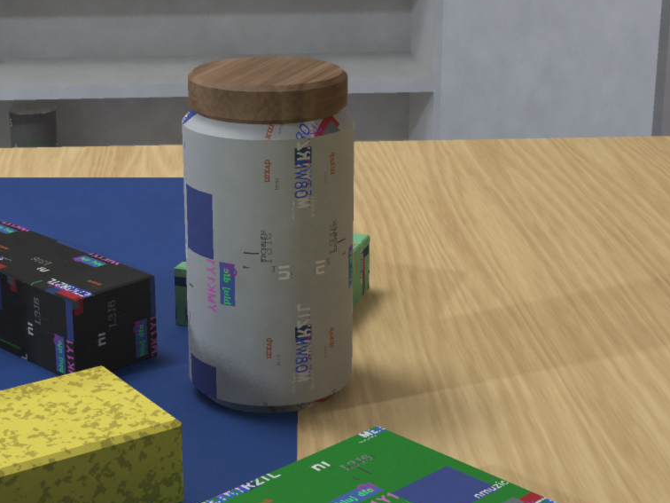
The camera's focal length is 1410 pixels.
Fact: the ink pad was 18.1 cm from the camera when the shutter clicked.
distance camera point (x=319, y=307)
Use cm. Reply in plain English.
The distance from the camera to point (x=319, y=307) is 56.4 cm.
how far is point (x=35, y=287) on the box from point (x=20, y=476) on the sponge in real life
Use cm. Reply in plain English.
The 3D distance between point (x=20, y=476) on the sponge and point (x=35, y=287) on the box comes to 17.1 cm.
